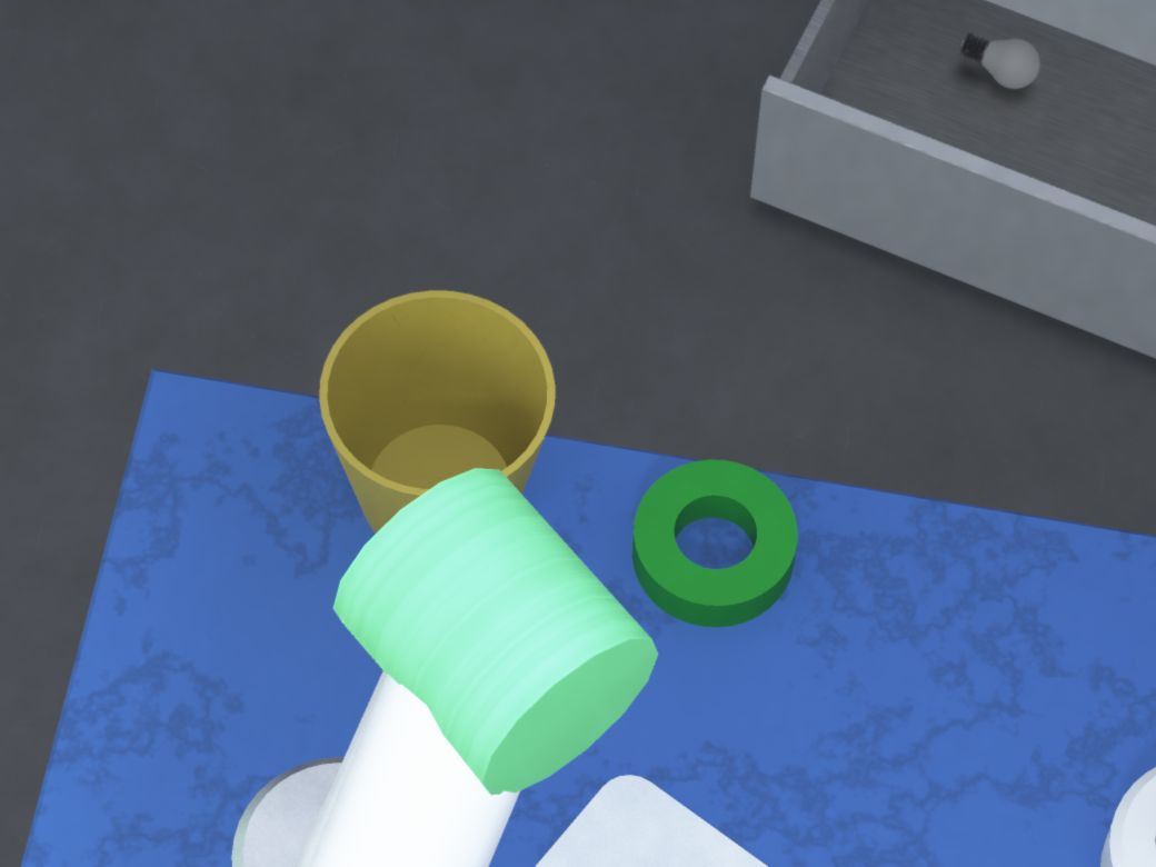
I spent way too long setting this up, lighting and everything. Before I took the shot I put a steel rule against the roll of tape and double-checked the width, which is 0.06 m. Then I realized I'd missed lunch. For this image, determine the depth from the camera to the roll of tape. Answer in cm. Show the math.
Real size ≈ 6.0 cm, as given
Opposite edges: (633, 543), (796, 543)
Size in the image = 796 - 633 = 163 px
Focal length ≈ 4020 px
Depth = focal length · real size / size in the image = 4020 · 6.0 / 163 = 148.0 cm
